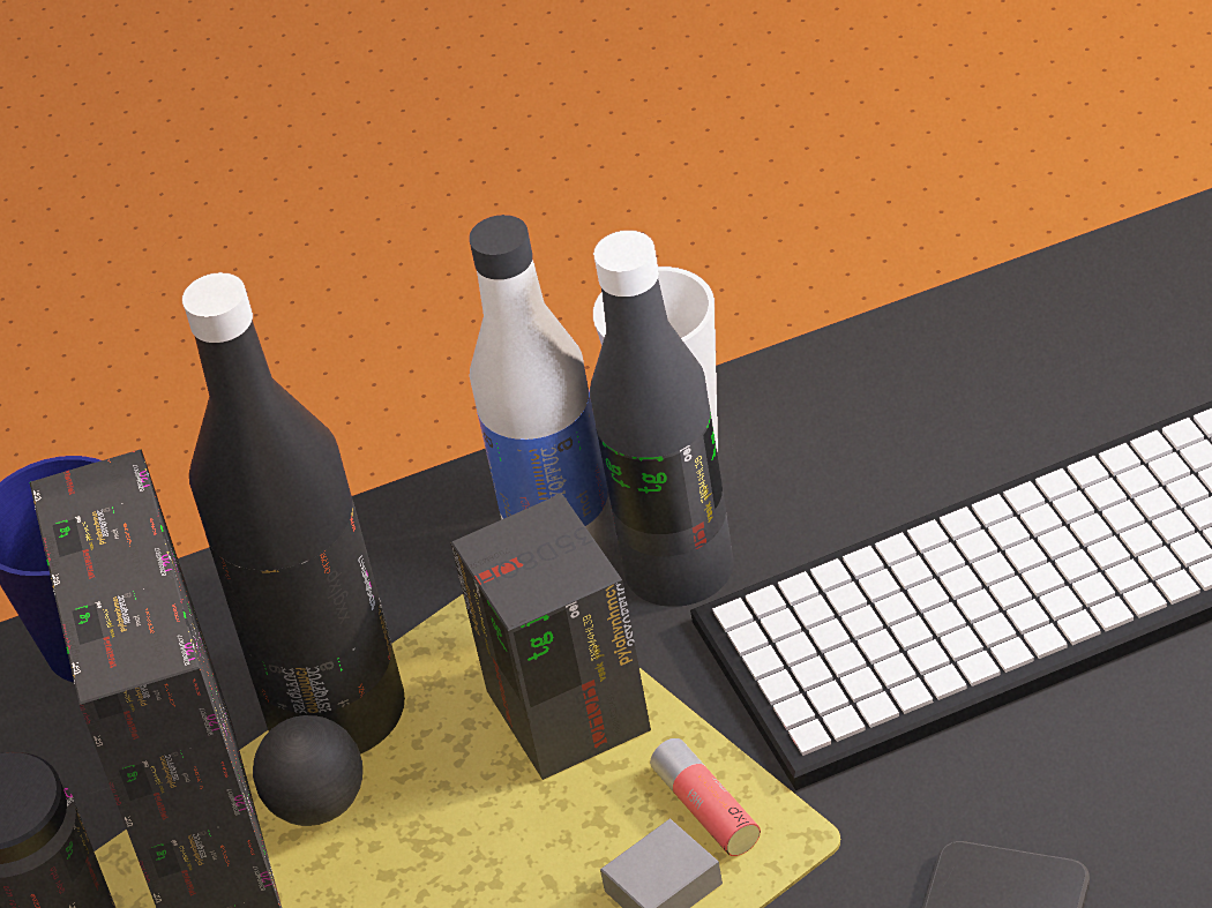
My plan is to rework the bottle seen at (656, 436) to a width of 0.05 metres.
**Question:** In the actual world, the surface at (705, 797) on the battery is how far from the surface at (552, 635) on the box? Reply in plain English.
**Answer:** Close to 0.11 metres.

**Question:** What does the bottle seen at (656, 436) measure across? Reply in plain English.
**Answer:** Around 0.06 metres, I'd say.

